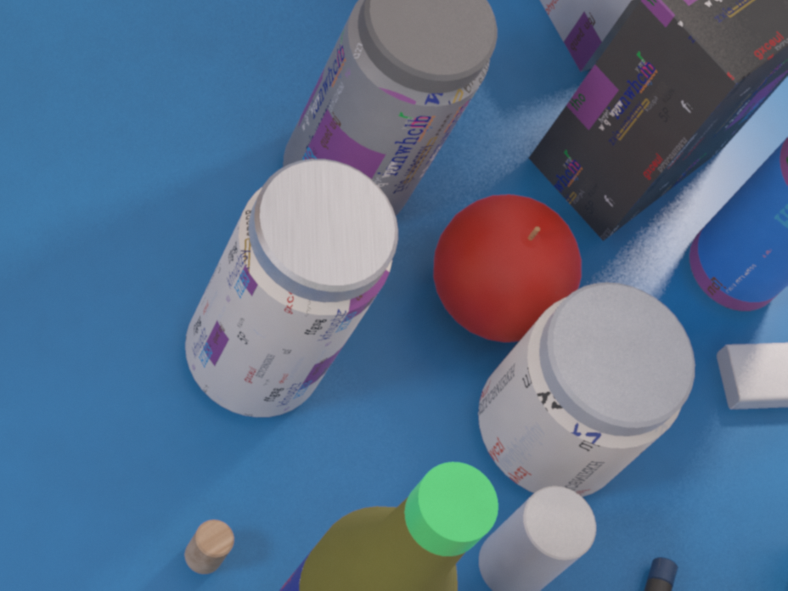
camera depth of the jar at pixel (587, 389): 35.6 inches
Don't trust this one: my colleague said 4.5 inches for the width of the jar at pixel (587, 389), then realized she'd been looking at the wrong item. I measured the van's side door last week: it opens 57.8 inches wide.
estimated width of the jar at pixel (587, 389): 3 inches
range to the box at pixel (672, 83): 37.4 inches
